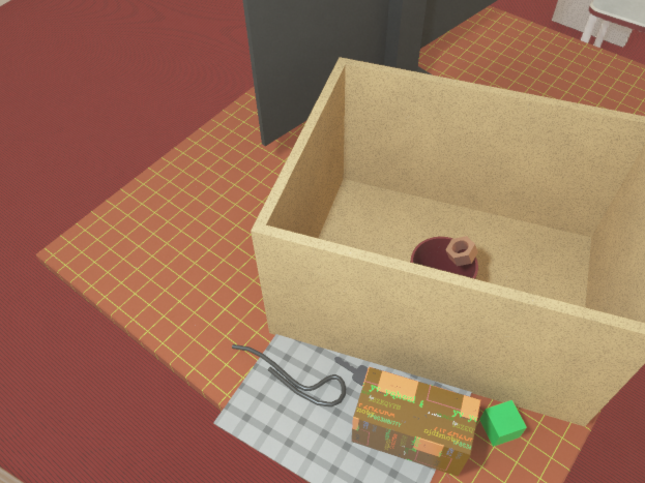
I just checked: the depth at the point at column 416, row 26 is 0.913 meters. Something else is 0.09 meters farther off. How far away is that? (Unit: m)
1.003
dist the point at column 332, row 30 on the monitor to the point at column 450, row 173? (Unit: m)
0.259
